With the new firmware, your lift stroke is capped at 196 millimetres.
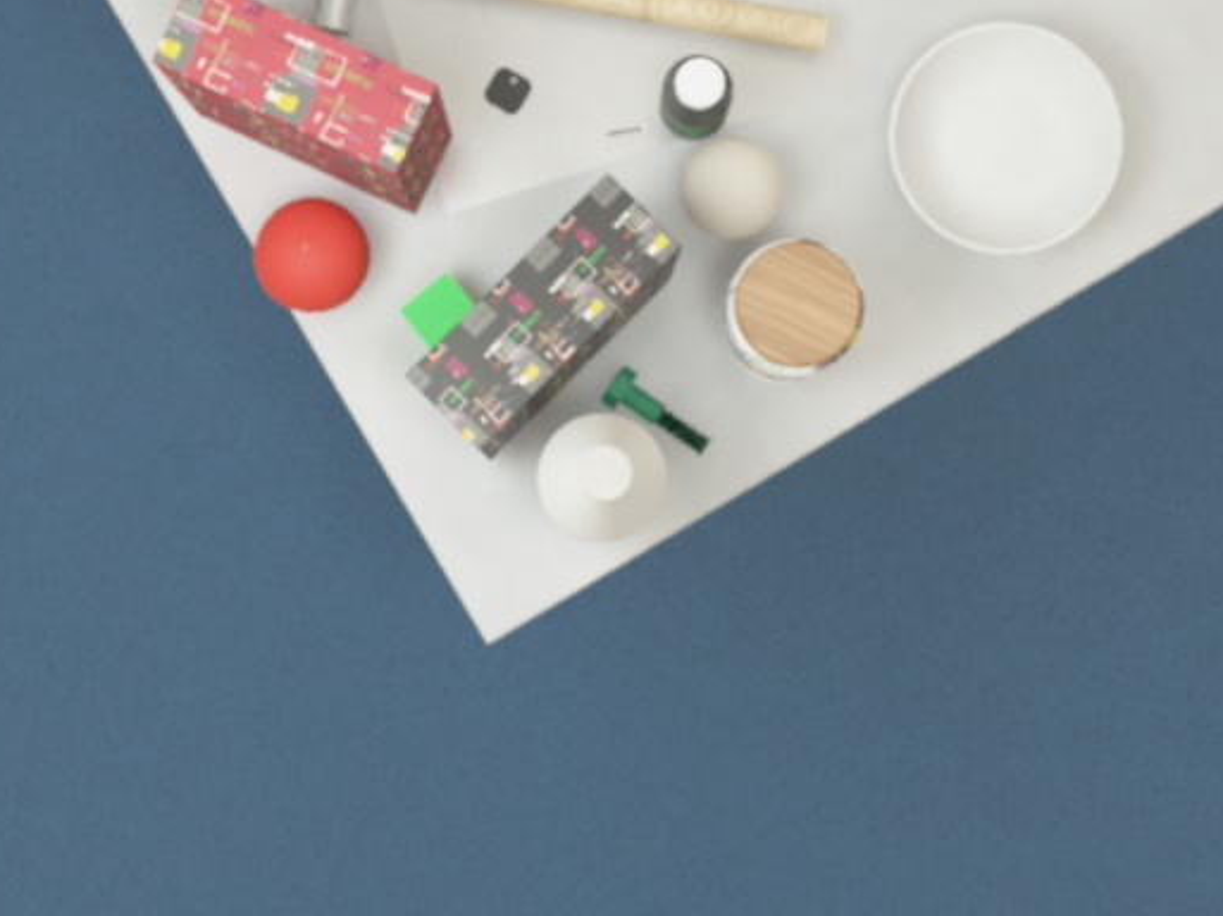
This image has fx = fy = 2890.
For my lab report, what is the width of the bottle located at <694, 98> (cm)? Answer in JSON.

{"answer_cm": 4}

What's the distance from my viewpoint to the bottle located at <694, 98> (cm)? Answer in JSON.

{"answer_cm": 180}

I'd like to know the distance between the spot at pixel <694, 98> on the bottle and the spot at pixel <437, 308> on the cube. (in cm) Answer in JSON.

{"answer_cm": 22}

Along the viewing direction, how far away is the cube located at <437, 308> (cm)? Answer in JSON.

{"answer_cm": 186}

